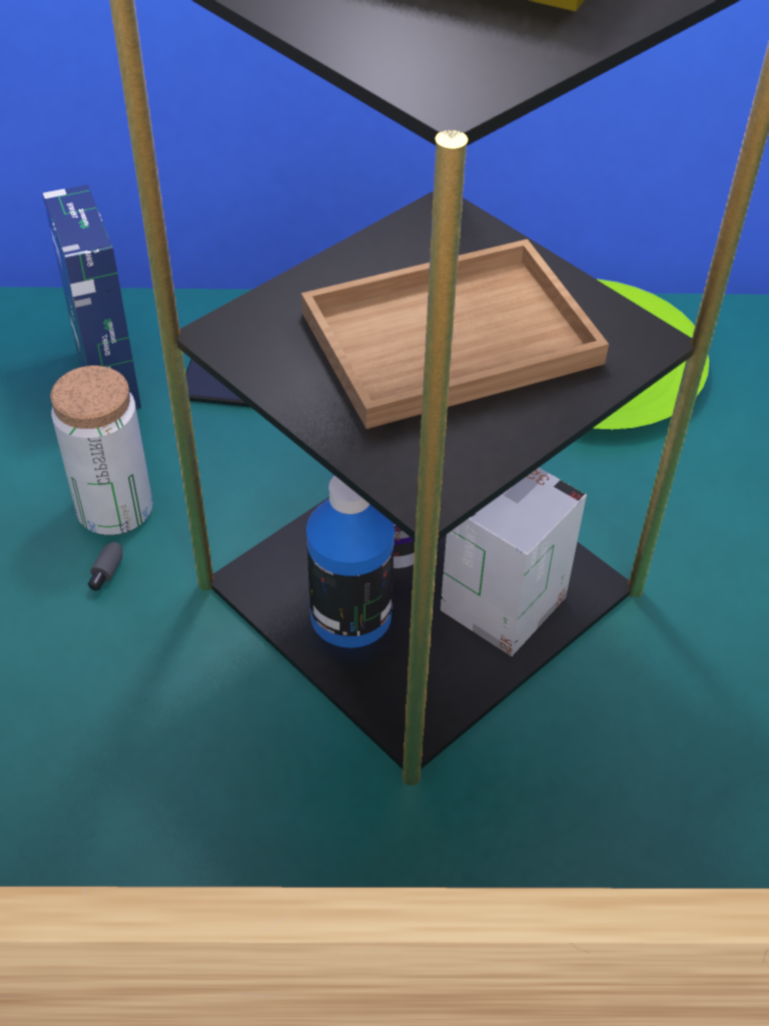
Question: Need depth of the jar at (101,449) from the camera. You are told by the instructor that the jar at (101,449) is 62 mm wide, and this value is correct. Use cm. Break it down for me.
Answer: Real size = 6.2 cm, as given
Edge pixels: (63, 459), (140, 440)
Size in pixels = sqrt((140 - 63)^2 + (459 - 440)^2) = 79 px
Focal length: about 1270 px
Depth = focal length * real size / size in pixels = 1270 * 6.2 / 79 = 99.7 cm
